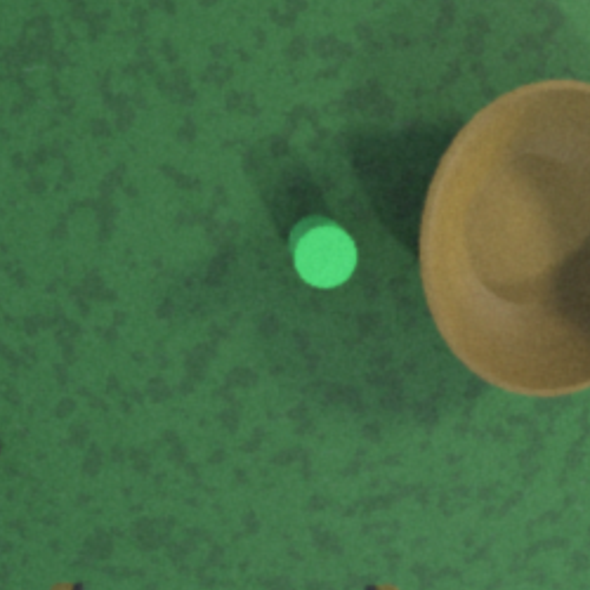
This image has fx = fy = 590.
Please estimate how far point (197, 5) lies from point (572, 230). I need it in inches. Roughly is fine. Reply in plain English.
Going straight from point (197, 5) to point (572, 230) covers 7 in.
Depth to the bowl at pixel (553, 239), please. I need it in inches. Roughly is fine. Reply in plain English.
In camera coordinates, the bowl at pixel (553, 239) has a depth of 10 in.
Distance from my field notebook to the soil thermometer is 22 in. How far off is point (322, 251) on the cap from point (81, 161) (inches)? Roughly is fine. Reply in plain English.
The 3D distance between point (322, 251) on the cap and point (81, 161) comes to 4 in.
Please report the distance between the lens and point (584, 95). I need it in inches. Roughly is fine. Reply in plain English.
Along the camera's viewing axis, point (584, 95) is 8 in out.
